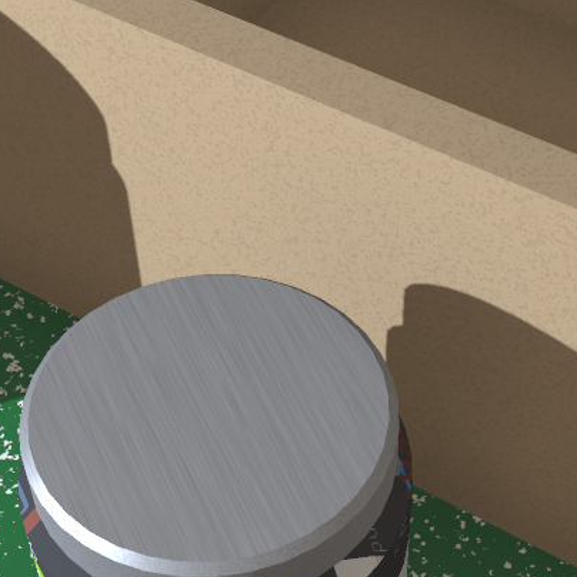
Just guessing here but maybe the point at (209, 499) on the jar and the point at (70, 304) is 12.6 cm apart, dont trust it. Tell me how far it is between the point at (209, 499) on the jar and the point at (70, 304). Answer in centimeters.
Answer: 17.4 cm
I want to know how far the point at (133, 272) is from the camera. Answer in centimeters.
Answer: 42.5 cm
